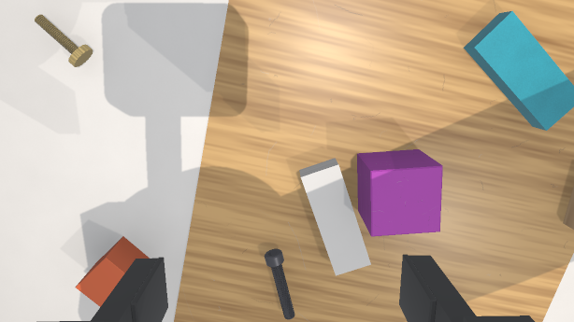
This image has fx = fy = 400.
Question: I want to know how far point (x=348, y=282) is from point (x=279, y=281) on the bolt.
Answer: 5 cm

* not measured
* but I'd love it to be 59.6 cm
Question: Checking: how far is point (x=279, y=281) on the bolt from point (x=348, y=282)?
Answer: 5 cm

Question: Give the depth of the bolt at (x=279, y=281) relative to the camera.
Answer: 26.9 cm

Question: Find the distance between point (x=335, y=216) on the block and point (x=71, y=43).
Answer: 18.7 cm

